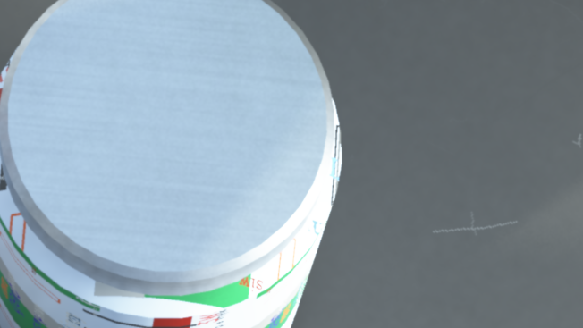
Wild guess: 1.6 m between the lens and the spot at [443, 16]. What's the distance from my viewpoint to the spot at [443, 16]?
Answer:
Approximately 0.878 m.
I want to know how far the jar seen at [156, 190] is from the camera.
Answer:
Approximately 0.721 m.
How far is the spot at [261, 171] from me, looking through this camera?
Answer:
Approximately 0.724 m.
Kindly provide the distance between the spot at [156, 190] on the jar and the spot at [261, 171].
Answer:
Approximately 0.025 m.
